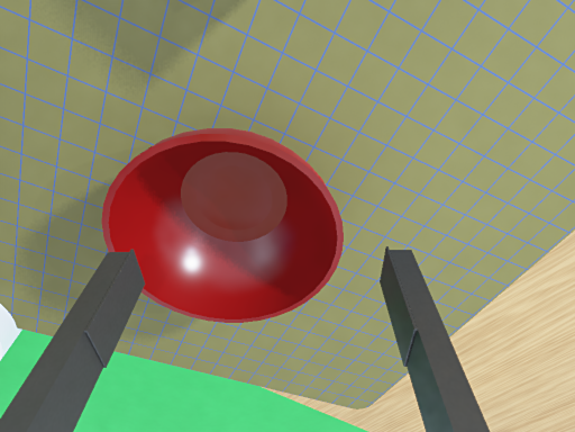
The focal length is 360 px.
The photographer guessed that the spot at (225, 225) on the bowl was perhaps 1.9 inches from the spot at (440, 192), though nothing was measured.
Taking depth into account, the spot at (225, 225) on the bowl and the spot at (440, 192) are 5.1 inches apart.
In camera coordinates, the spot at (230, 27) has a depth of 6.2 inches.
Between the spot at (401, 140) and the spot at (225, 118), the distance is 3.7 inches.
